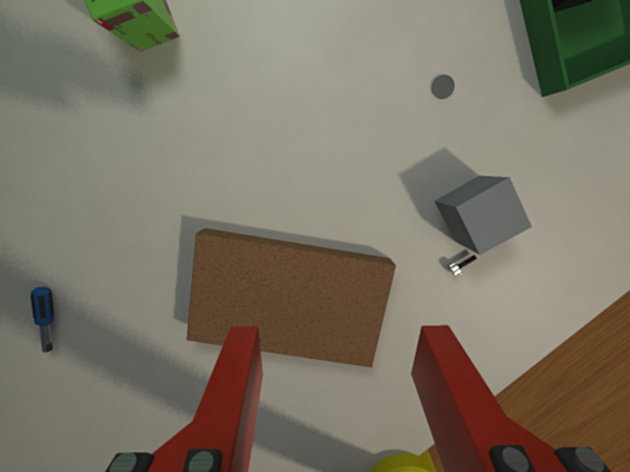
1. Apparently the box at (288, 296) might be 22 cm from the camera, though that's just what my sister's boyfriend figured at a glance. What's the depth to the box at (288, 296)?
It's roughly 30.8 cm from the lens.
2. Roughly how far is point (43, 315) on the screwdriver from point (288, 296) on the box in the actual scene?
It comes to 25.5 cm.
